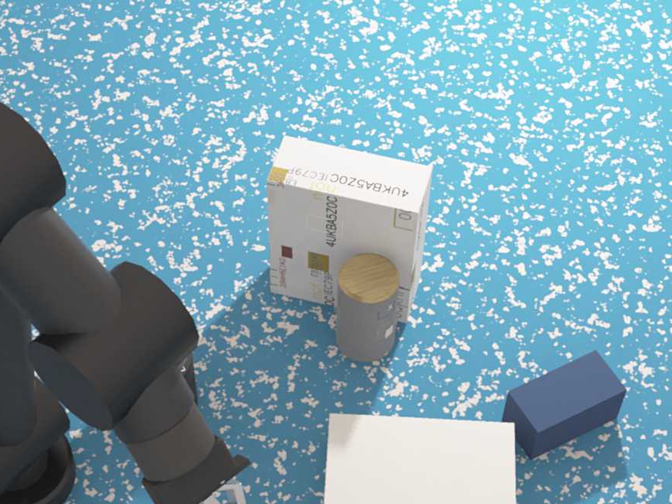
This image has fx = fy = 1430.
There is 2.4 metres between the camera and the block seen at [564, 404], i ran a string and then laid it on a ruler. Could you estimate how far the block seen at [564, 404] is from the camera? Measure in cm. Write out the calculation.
Distance = 240.0 cm (as stated)
There's nothing to calculate: the depth is 240.0 cm.
